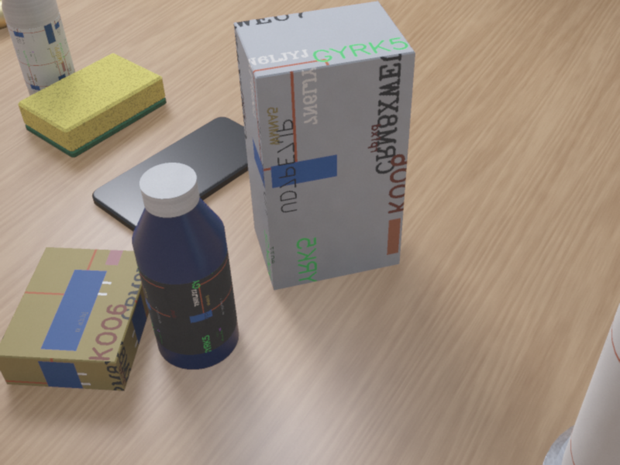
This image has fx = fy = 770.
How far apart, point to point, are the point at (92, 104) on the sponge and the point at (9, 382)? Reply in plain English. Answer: My estimate is 265 millimeters.
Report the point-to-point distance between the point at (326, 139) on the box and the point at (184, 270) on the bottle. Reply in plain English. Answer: Around 112 millimeters, point to point.
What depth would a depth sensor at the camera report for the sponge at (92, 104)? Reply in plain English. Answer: Approximately 646 millimeters.
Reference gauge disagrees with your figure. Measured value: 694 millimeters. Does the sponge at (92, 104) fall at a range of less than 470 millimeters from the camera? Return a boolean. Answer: false
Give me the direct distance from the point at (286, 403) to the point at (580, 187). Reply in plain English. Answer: 316 millimeters
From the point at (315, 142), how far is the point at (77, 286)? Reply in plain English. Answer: I get 193 millimeters.
